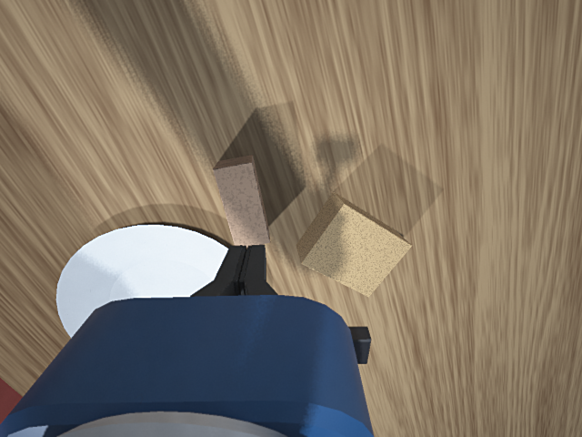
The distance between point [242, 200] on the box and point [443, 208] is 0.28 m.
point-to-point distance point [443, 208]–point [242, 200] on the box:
0.28 m
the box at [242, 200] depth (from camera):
0.292 m
